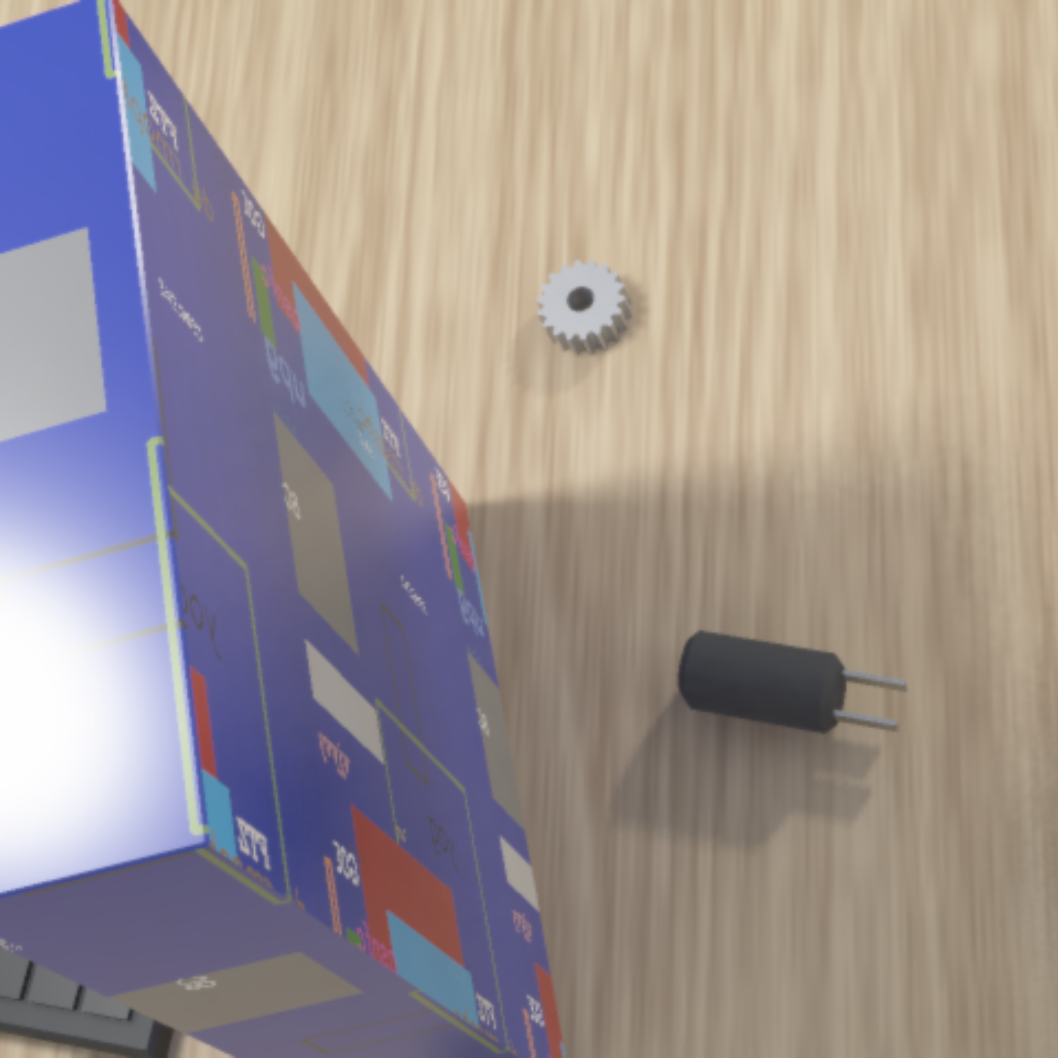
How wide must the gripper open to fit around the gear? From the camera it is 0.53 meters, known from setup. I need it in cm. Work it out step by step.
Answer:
Distance ≈ 53.0 cm (given)
Endpoints: (544, 328), (625, 287)
Apparent span = √((625 - 544)² + (328 - 287)²) = 91 px
Focal length ≈ 2230 px
Real span = distance × apparent span / focal length = 53.0 × 91 / 2230 = 2.2 cm
